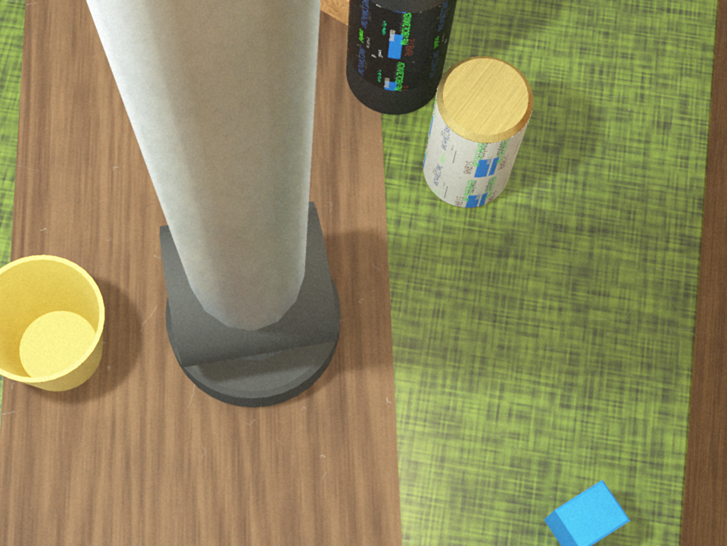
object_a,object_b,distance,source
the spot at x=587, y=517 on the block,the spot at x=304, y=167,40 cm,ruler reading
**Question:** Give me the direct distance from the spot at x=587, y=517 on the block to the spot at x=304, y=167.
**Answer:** You said it's 40 cm.

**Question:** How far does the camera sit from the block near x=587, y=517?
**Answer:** 82.9 cm from the camera.

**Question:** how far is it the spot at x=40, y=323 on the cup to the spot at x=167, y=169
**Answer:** Straight line: 45.5 cm.

